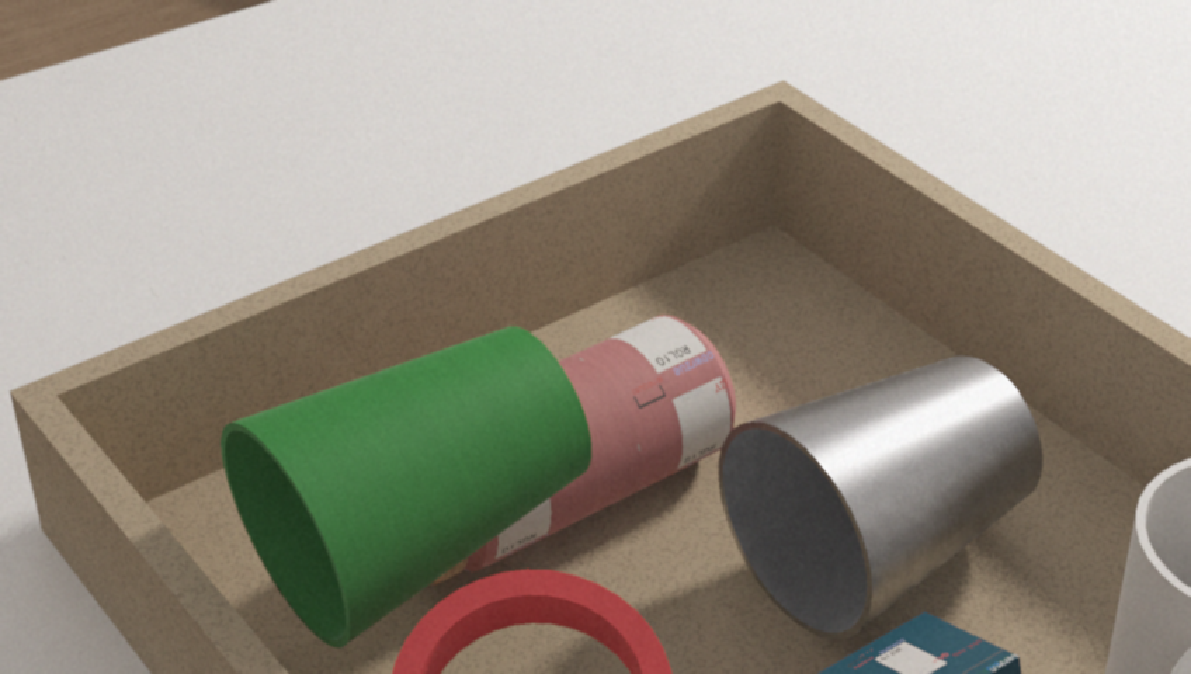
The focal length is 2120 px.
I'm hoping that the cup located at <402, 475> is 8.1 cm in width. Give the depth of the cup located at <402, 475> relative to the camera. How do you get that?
Actual span ≈ 7.4 cm
Edges: (368, 376), (460, 560)
Span in the image = √((460 - 368)² + (560 - 376)²) = 206 px
Depth = focal length × actual span / span in the image = 2120 × 7.4 / 206 = 76.2 cm
